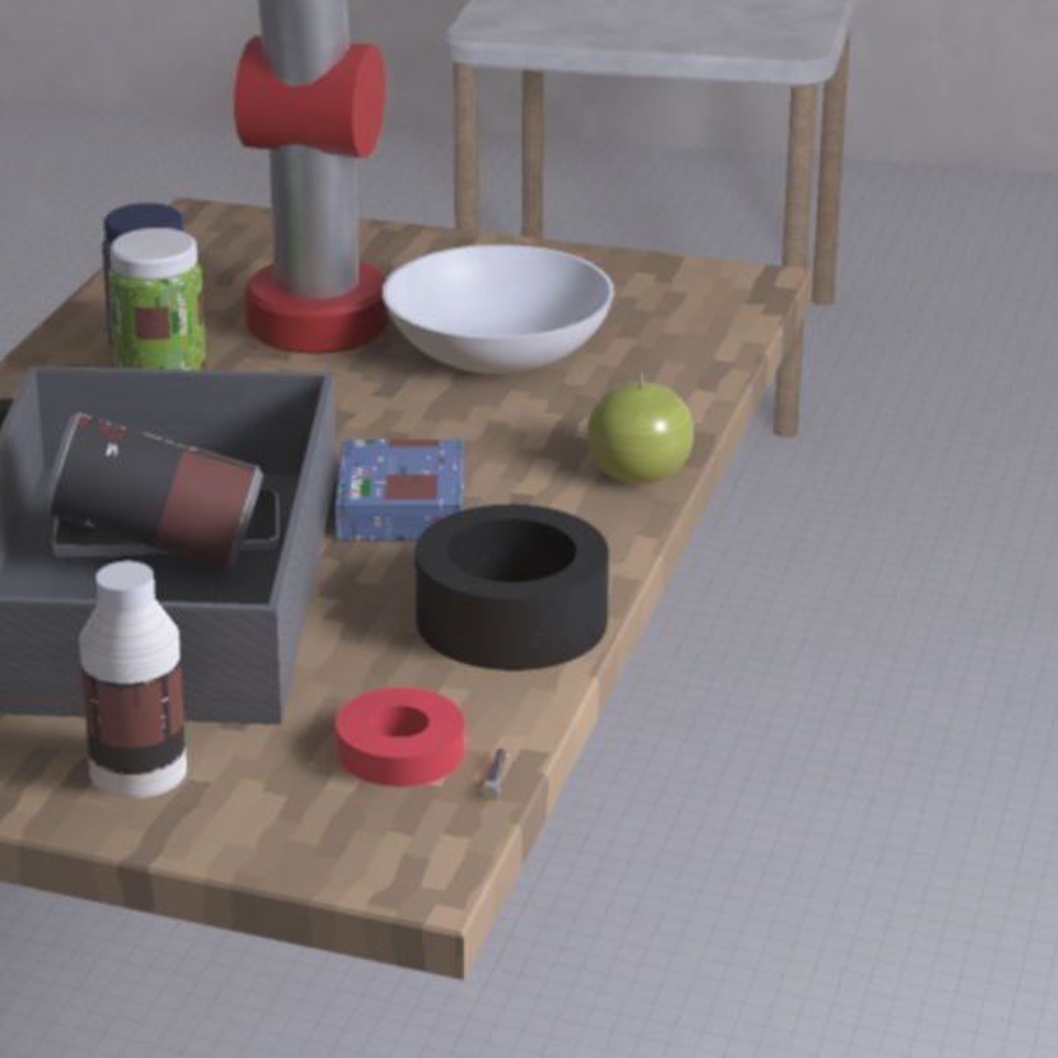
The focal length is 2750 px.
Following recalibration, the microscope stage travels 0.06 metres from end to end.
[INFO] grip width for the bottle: 0.05 metres
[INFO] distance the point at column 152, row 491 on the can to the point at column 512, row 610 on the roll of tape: 0.23 metres
